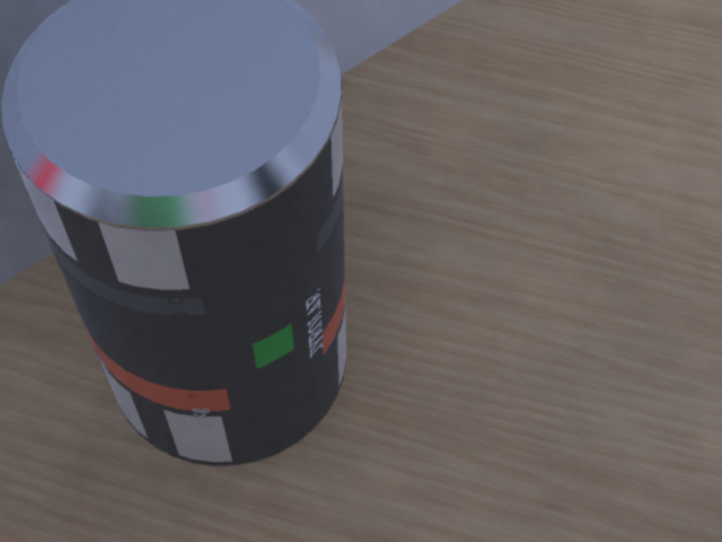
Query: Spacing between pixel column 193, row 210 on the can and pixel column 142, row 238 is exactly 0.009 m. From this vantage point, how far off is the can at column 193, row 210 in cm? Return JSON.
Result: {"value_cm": 15.8}
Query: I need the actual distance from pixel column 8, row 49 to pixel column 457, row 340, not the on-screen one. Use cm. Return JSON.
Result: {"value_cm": 11.3}
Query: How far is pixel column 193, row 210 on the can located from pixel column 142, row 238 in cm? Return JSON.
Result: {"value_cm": 0.9}
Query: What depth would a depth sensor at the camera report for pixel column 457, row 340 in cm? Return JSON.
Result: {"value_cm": 25.4}
